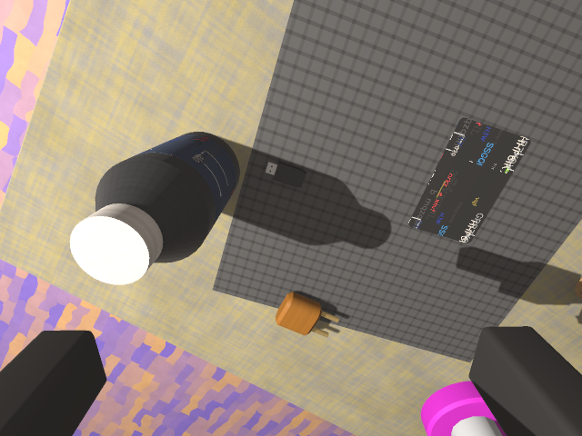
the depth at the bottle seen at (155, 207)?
0.131m
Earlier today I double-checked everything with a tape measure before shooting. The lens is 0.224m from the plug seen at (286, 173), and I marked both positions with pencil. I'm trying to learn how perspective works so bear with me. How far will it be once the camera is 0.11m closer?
0.114m
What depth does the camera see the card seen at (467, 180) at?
0.229m
